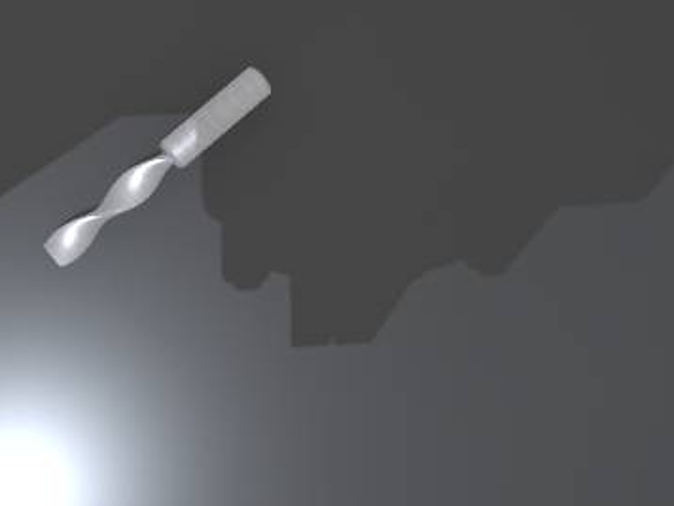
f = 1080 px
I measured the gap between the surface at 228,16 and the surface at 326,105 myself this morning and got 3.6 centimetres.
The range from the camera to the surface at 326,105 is 29.4 centimetres.
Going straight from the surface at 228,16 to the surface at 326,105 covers 3.6 centimetres.
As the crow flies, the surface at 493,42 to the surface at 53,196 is 12.8 centimetres.
